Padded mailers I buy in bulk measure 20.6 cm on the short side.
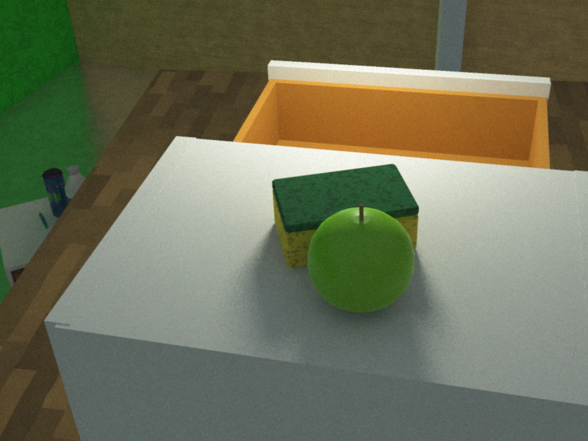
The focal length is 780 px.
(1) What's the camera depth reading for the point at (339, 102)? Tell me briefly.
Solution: I'd say 80 cm.
